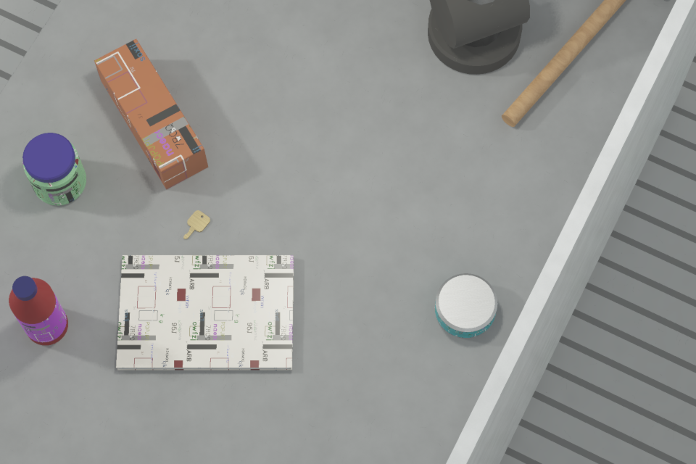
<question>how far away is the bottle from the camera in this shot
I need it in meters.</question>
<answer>2.1 m.</answer>
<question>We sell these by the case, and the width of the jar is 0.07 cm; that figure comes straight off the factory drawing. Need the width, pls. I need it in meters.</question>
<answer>I think there's been a mix-up: it looks like 0.07 m, not 0.07 cm.</answer>
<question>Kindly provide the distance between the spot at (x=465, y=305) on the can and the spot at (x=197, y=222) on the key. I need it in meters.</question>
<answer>0.4 m.</answer>
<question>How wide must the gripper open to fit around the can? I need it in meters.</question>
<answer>0.08 m.</answer>
